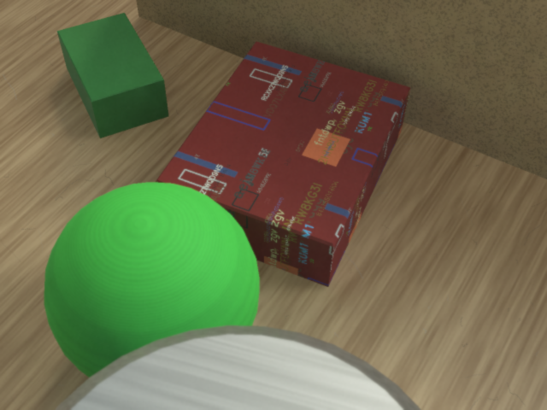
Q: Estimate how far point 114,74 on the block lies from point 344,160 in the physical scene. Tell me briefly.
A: Around 10.2 cm.
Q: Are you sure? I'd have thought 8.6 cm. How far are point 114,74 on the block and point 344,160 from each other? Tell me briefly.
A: Close to 10.2 cm.
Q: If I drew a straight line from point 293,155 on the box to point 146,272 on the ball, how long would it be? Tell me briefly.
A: Looks like 9.1 cm.
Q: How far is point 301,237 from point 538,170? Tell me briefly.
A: roughly 11.1 cm
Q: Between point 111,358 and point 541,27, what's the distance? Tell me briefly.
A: Just about 17.7 cm.
